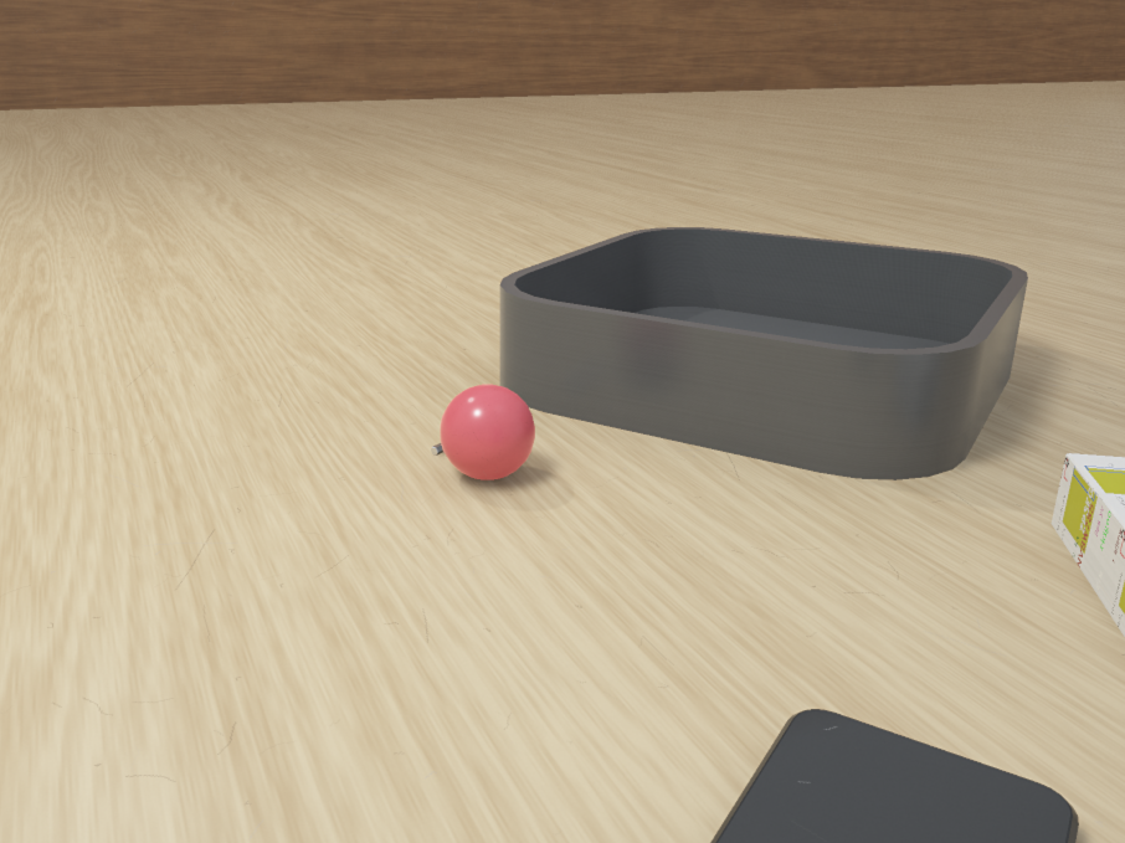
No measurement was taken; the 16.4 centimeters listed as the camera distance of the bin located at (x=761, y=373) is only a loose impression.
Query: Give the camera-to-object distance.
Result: 43.4 centimeters
